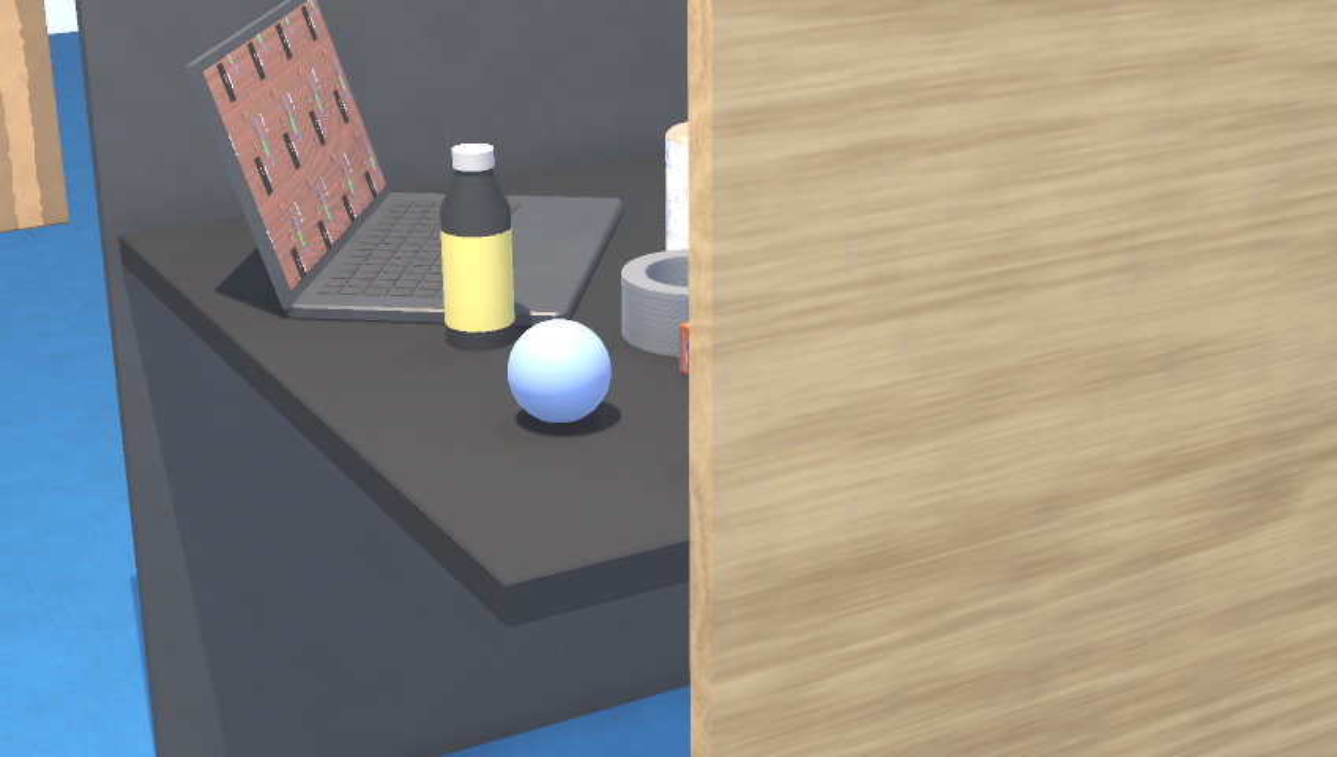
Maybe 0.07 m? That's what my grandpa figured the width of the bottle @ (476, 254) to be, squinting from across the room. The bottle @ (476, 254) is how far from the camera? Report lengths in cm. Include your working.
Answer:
Real size ≈ 5.1 cm
Edge pixels: (441, 249), (512, 245)
Size in the image = √((512 - 441)² + (249 - 245)²) = 71 px
Focal length ≈ 2100 px
Depth = focal length · real size / size in the image = 2100 · 5.1 / 71 = 150.8 cm
